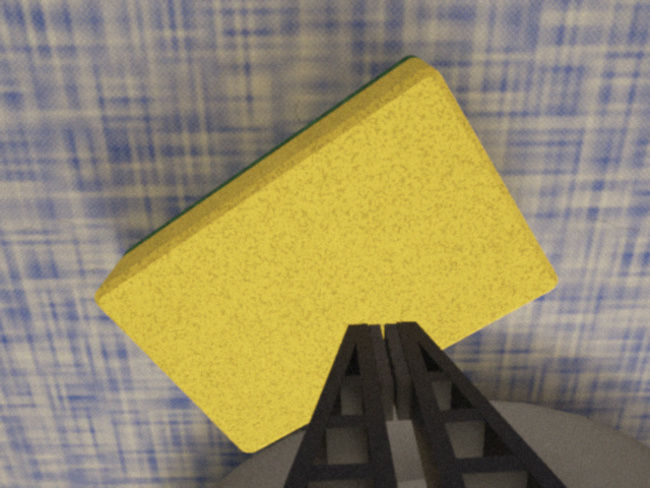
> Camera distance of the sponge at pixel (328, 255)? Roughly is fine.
Roughly 15 centimetres
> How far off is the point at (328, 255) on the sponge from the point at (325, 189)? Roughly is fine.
Roughly 2 centimetres
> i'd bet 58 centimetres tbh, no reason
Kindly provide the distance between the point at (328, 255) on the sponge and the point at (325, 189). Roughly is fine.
Roughly 2 centimetres
